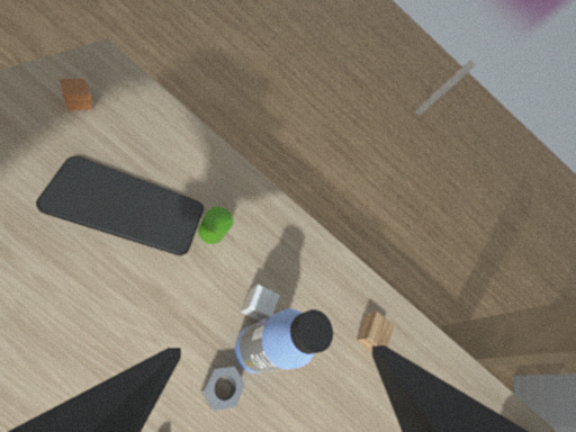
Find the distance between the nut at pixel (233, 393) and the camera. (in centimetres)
Roughly 28 cm.

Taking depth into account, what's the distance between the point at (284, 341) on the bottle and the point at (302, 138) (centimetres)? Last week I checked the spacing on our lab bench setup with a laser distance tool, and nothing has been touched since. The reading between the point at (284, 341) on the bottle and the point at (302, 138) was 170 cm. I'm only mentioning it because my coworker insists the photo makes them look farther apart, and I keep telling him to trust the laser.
From what you told me, 170 cm.

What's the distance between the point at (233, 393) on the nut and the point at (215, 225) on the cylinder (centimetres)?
Straight line: 15.8 cm.

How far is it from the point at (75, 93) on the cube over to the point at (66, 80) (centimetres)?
It comes to 1.9 cm.

